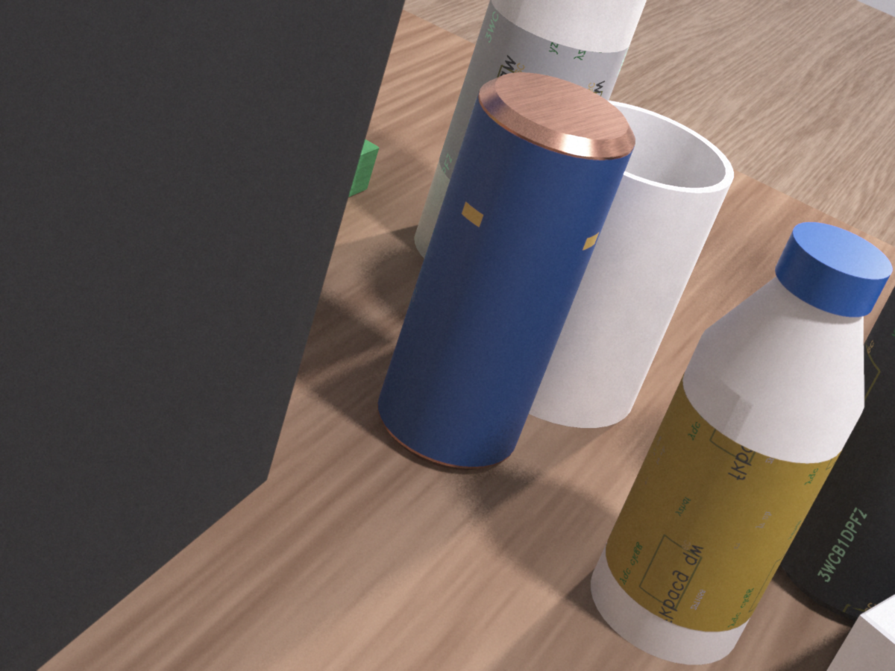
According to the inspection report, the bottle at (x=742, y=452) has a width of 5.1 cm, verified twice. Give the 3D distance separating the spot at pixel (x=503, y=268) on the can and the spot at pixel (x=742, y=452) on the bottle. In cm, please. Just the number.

9.9

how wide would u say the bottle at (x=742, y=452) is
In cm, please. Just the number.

5.1

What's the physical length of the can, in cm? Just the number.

14

